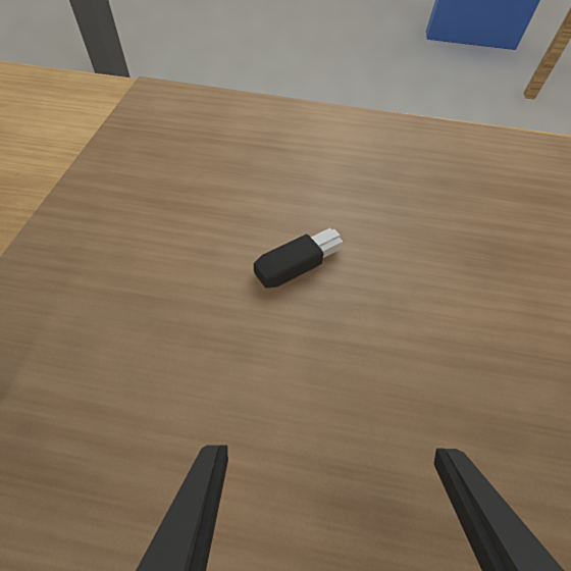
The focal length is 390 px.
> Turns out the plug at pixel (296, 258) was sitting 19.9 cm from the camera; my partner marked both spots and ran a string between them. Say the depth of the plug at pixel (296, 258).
19.9 cm
